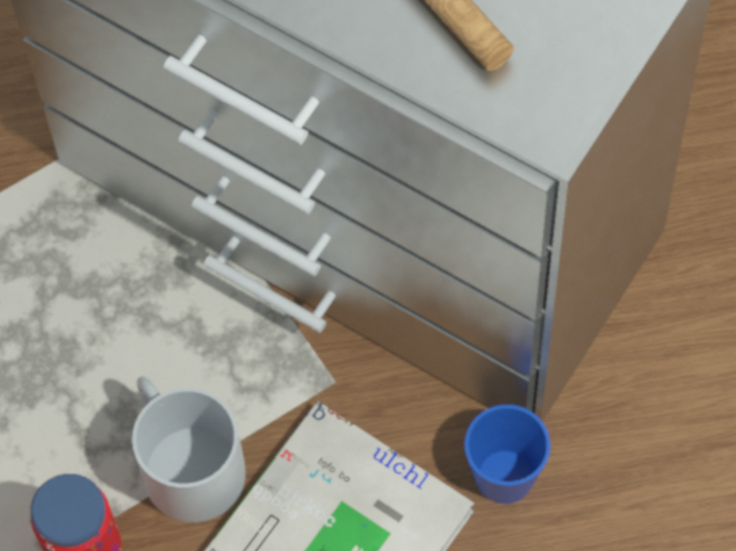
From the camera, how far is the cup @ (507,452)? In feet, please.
7.2 ft
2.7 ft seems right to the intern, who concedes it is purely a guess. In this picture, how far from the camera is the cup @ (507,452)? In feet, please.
7.2 ft
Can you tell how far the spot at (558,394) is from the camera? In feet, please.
7.3 ft
